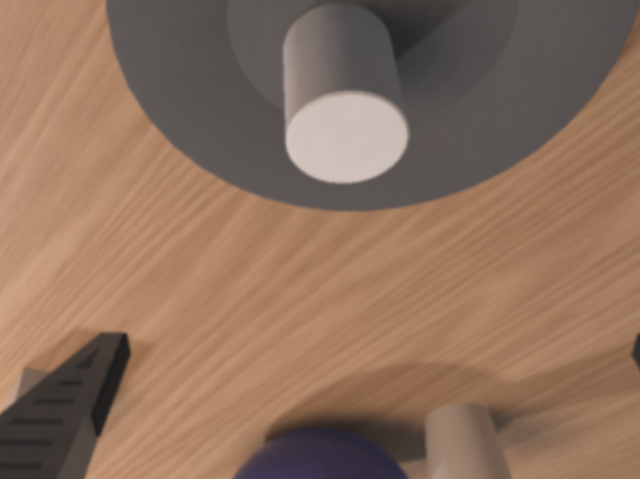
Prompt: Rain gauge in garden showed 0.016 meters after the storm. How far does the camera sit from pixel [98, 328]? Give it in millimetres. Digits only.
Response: 438

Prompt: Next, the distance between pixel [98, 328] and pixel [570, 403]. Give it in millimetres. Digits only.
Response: 369

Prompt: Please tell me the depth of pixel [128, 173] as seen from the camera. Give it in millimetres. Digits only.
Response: 334

